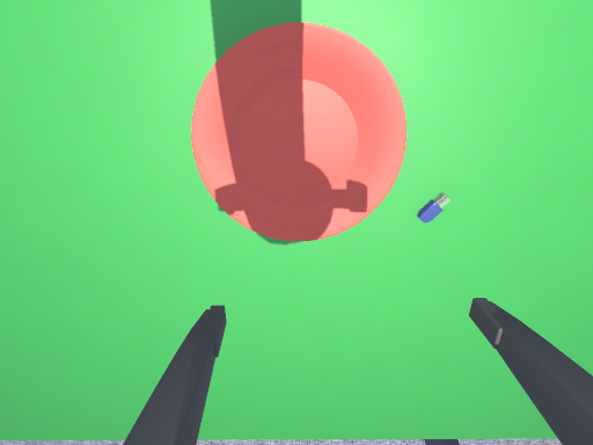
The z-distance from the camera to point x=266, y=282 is 19 in.
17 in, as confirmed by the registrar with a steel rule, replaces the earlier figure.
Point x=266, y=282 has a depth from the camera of 17 in.
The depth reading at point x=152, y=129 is 14 in.
